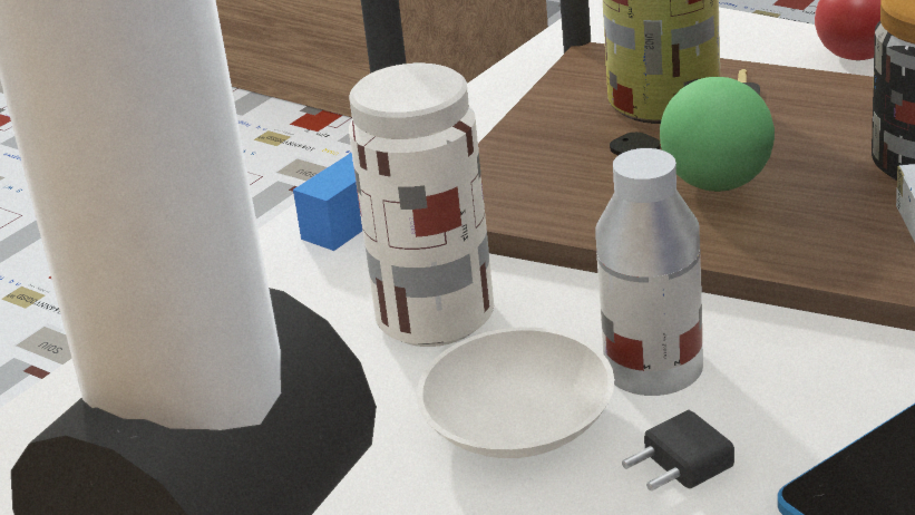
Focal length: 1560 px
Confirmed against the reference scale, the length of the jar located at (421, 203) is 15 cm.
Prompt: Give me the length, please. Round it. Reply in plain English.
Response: The longest visible dimension of the jar located at (421, 203) is 15 cm.

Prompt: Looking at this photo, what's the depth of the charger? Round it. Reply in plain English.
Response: The distance from the camera to the charger is 72 cm.

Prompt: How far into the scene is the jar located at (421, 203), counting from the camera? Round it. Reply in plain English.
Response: The jar located at (421, 203) sits 79 cm from the camera.

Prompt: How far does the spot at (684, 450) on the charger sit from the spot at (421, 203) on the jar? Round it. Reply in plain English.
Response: The segment joining the spot at (421, 203) on the jar and the spot at (684, 450) on the charger has a length of 18 cm.

